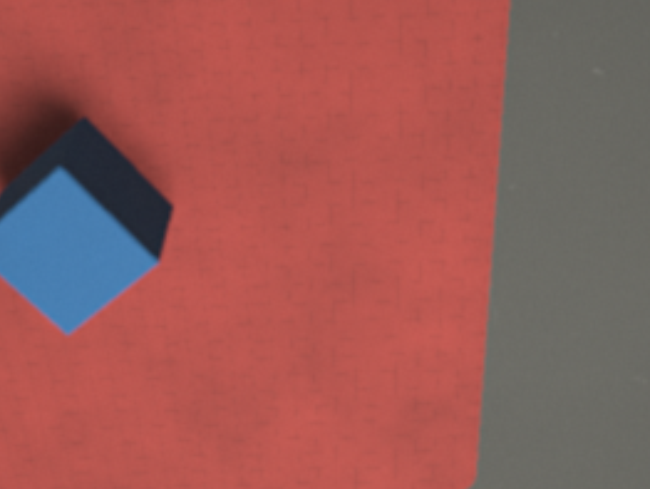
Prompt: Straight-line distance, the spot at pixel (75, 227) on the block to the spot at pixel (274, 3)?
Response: Between the spot at pixel (75, 227) on the block and the spot at pixel (274, 3), the distance is 11.6 cm.

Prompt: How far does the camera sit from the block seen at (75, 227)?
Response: The camera is separated from the block seen at (75, 227) by 40 cm.

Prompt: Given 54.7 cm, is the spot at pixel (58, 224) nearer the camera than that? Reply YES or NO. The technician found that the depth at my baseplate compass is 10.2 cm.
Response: YES.

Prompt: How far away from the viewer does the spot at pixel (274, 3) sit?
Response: The spot at pixel (274, 3) is at a depth of 41.7 cm.

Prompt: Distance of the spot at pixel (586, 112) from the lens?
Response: The spot at pixel (586, 112) is at a depth of 43.9 cm.

